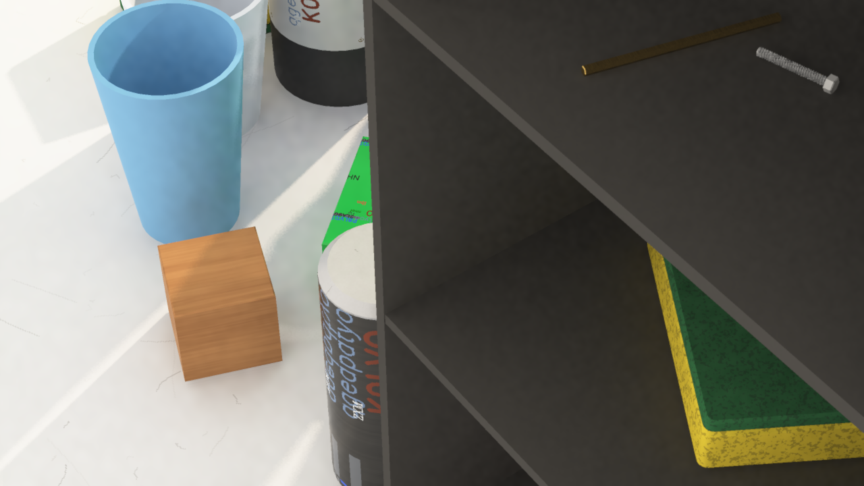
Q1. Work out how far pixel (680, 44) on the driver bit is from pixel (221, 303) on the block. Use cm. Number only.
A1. 34.2

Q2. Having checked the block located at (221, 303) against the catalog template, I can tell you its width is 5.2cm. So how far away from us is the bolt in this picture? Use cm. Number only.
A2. 54.4

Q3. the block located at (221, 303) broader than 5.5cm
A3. No.

